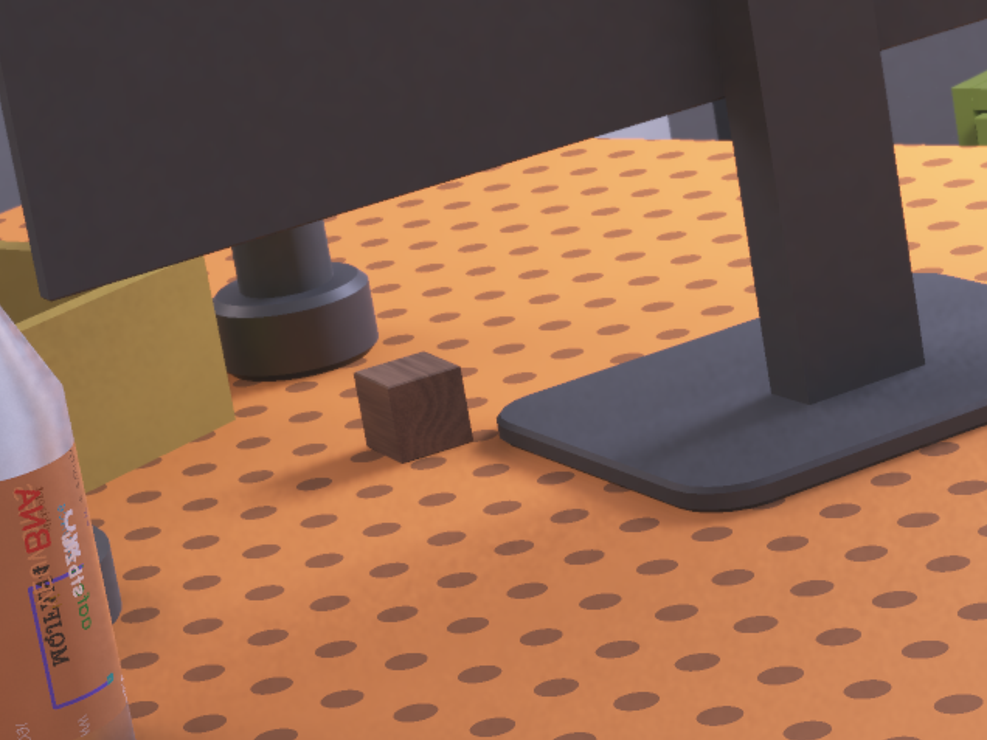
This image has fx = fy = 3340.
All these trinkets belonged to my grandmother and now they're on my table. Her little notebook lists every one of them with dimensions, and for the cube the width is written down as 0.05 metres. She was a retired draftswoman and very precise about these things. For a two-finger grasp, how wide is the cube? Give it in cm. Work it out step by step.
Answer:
True span = 5.0 cm (your figure)
Answer: 5.0 cm
